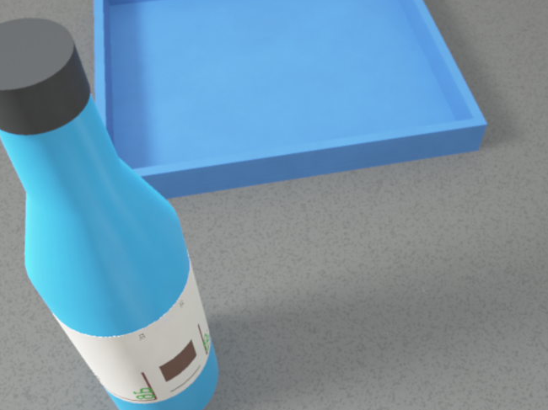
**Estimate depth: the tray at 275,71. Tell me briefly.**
The camera is separated from the tray at 275,71 by 50.8cm.

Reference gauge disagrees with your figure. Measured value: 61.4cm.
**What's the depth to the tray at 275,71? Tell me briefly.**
The range from the camera to the tray at 275,71 is 61.4cm.

